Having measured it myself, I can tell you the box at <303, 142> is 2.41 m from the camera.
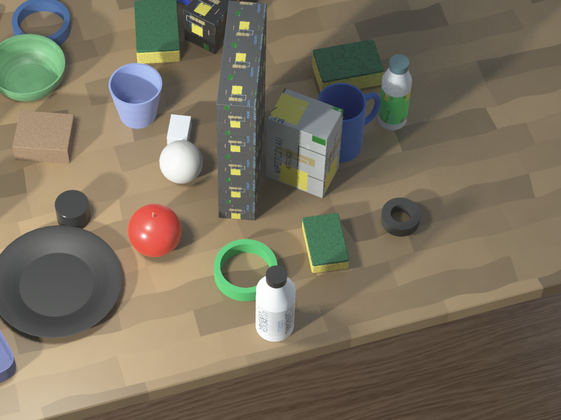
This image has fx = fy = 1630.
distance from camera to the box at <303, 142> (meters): 2.41
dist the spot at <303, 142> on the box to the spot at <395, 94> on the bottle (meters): 0.19
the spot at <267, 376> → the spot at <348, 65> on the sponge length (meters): 0.79
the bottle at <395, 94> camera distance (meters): 2.5
